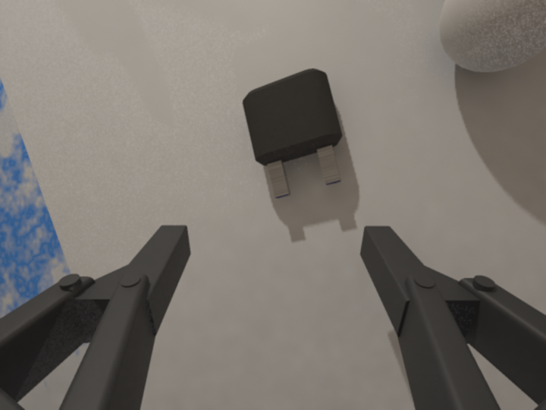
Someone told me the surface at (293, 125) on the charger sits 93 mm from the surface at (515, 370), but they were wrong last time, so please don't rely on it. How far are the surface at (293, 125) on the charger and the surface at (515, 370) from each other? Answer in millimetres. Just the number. 98
